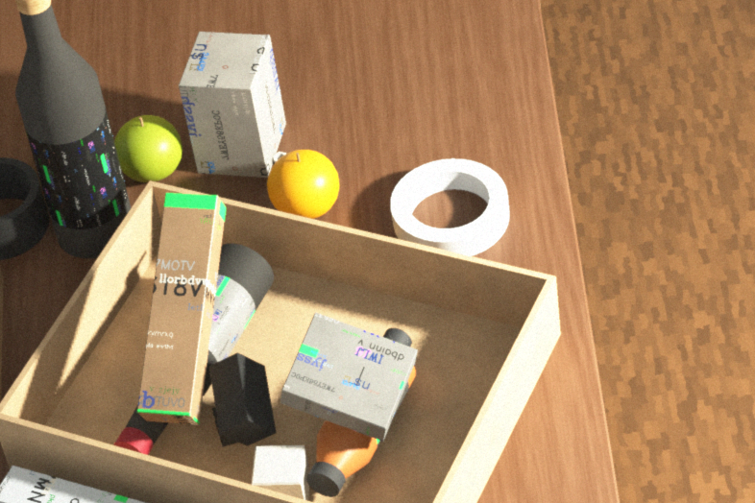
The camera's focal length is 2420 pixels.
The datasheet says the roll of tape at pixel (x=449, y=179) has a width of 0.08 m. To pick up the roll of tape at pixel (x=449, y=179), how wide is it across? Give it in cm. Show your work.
Real span = 8.0 cm (your figure)
There's nothing to calculate: the width is 8.0 cm.
